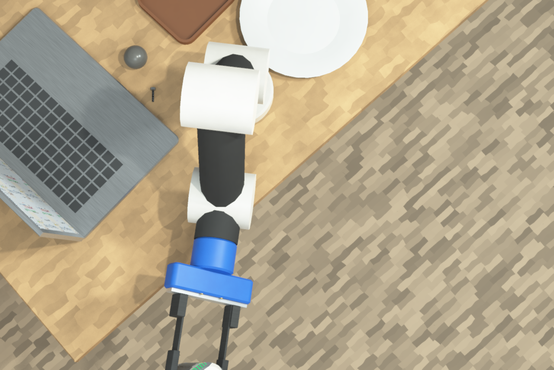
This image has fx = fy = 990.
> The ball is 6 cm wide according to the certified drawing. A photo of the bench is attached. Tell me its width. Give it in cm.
6 cm.
